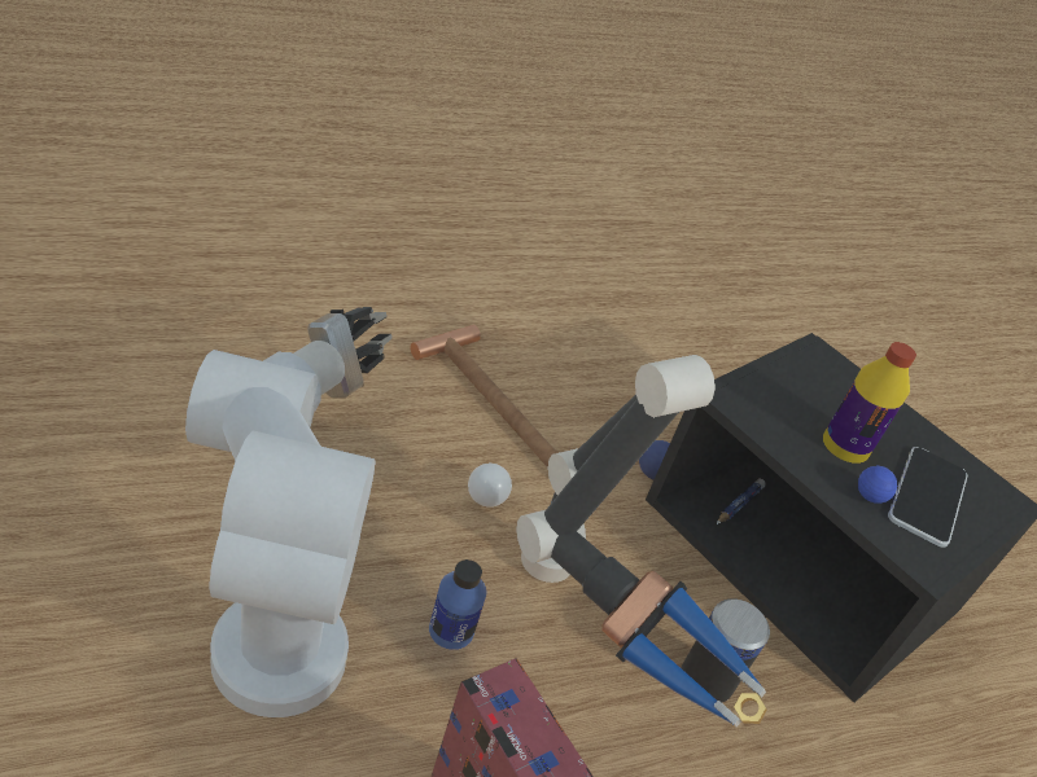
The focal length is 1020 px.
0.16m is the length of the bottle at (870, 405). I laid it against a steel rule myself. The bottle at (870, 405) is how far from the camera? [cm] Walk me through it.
Physical size ≈ 16.0 cm, as given
Edge pixels: (839, 457), (907, 344)
Size in pixels = √((907 - 839)² + (457 - 344)²) = 132 px
Distance from the camera = focal length × physical size / size in pixels = 1020 × 16.0 / 132 = 123.6 cm
